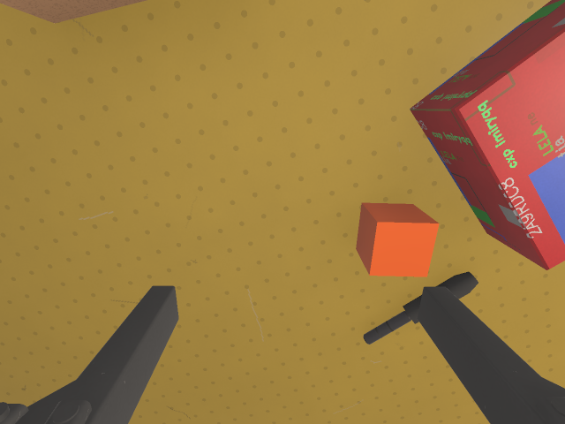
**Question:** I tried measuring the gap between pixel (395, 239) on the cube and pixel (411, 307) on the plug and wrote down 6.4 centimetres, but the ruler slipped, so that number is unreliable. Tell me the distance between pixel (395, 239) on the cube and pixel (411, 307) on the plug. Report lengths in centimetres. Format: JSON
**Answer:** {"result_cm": 6}

